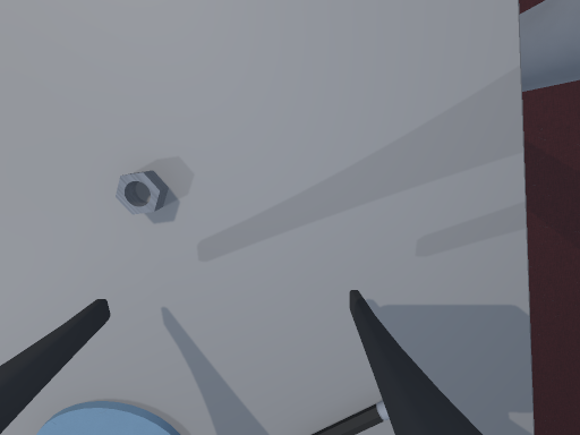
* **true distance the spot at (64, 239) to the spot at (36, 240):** 1.2 centimeters
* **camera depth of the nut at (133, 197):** 11.6 centimeters
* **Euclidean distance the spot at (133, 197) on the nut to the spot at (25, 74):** 6 centimeters
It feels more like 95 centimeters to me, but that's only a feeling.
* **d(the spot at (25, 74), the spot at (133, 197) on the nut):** 6 centimeters
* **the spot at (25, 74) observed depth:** 10.7 centimeters
